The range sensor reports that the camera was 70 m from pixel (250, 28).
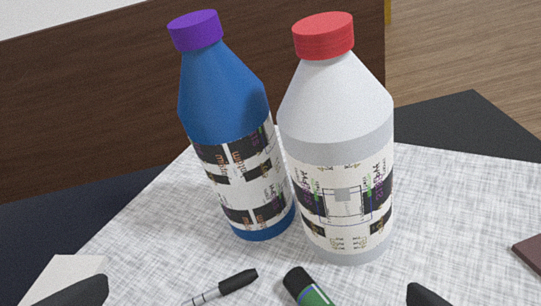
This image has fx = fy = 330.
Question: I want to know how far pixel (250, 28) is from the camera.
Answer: Roughly 0.596 m. The 70 m figure must have the wrong number or unit.

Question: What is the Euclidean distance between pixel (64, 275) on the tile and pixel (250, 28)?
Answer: 0.476 m

